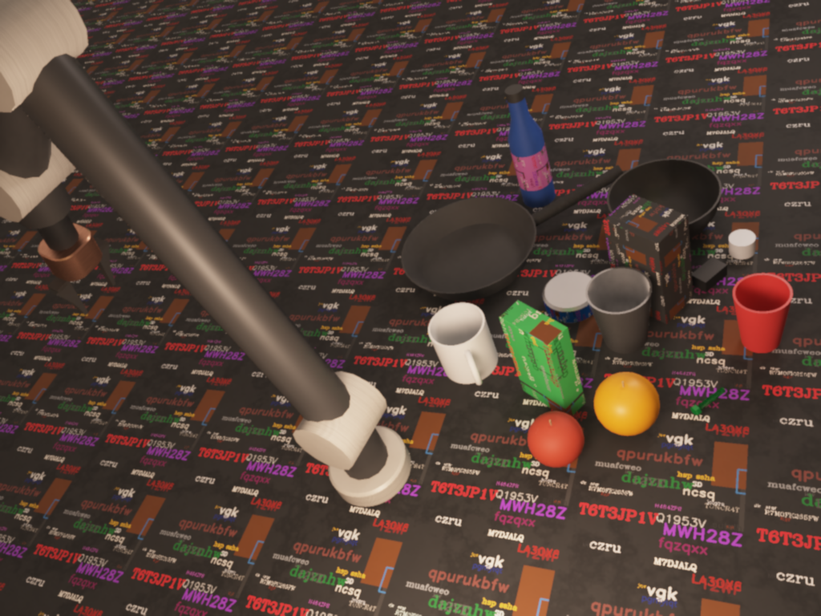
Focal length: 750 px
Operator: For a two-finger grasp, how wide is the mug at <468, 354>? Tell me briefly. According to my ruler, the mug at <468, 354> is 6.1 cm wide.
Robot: The physical width of the mug at <468, 354> comes out to 6.1 cm.
